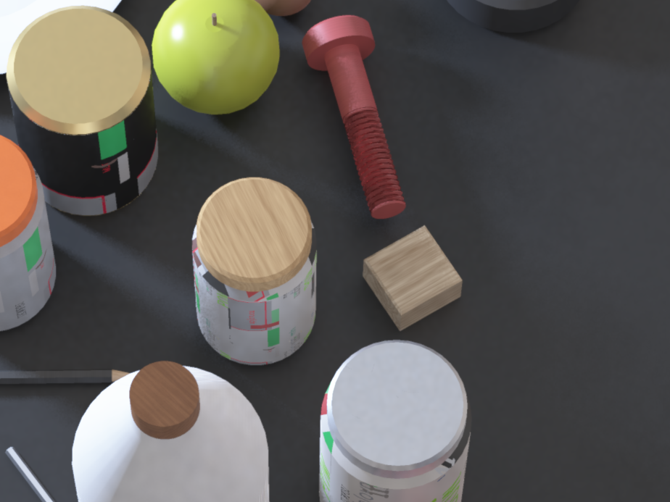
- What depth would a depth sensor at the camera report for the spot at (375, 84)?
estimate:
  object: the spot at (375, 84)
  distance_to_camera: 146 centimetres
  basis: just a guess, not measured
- 185 centimetres
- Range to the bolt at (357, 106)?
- 181 centimetres
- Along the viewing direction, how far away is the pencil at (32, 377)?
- 177 centimetres
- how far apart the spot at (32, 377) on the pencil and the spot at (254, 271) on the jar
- 16 centimetres
